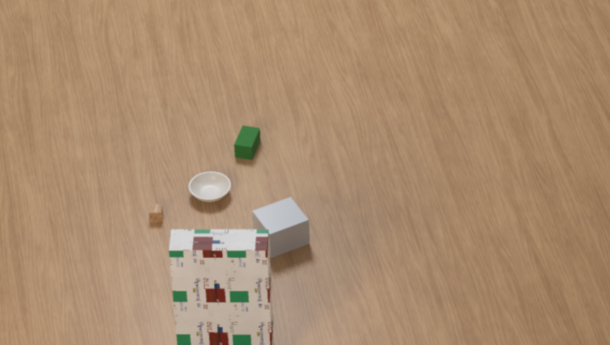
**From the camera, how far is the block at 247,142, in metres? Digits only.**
4.8

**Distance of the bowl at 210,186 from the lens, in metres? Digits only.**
4.75

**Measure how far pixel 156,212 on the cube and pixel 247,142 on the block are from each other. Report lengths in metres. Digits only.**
0.27

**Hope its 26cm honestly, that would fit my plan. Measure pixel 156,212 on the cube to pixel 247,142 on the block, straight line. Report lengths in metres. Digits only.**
0.27

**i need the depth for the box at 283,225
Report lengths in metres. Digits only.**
4.57

